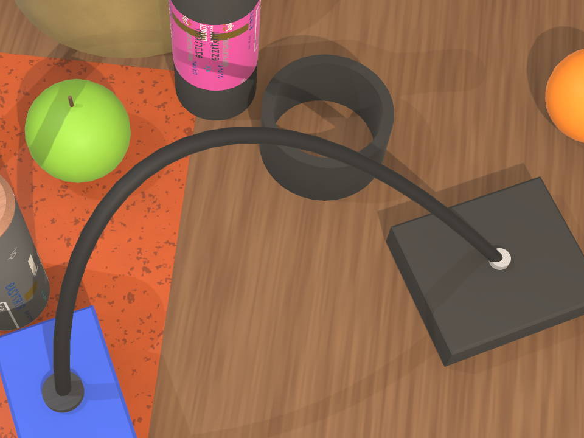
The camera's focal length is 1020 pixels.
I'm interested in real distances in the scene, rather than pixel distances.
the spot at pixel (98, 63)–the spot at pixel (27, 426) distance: 30 cm
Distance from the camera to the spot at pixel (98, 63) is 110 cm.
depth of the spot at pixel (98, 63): 110 cm
